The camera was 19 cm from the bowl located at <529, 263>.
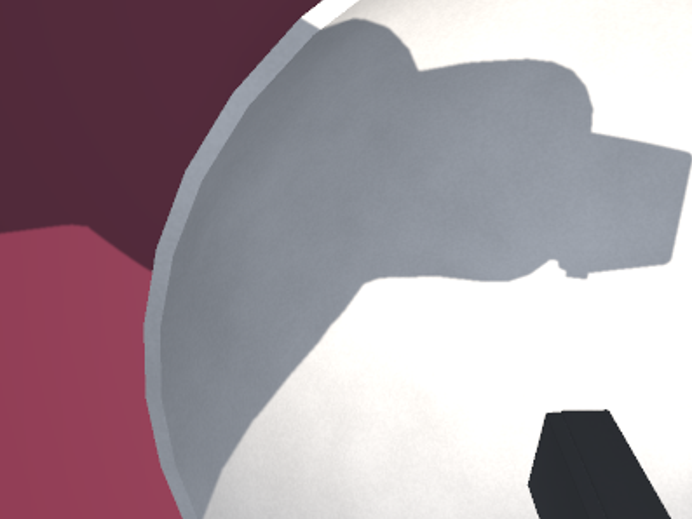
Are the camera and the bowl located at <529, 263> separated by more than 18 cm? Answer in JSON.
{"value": true}
